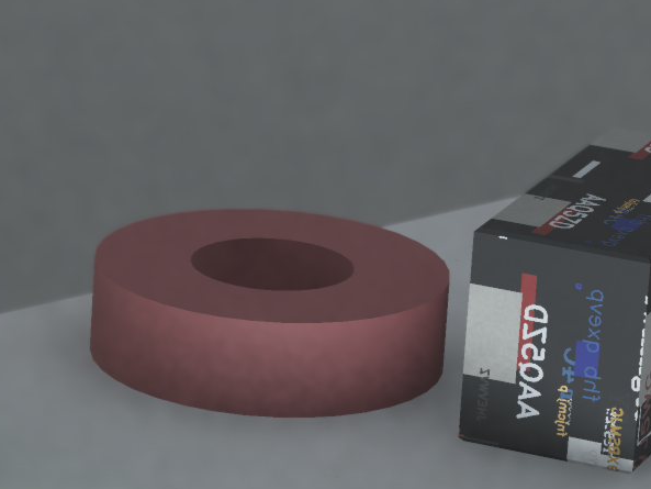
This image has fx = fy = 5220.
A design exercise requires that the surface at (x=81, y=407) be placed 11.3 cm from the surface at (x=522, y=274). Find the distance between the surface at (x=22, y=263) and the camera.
about 389.4 cm
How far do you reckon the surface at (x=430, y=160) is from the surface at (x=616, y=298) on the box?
about 274.7 cm
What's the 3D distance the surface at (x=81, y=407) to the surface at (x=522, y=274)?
about 8.8 cm
